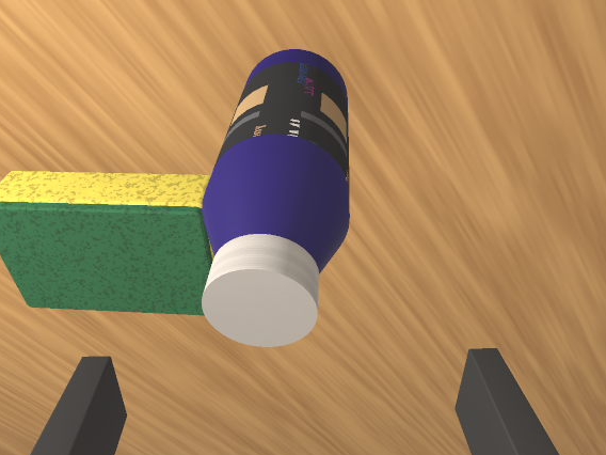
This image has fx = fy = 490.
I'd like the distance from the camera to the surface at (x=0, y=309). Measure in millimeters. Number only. 332
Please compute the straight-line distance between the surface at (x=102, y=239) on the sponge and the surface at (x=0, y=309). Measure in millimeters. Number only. 154
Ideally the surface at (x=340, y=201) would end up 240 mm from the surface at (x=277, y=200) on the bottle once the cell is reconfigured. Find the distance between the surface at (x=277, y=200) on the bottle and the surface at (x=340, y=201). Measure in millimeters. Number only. 22
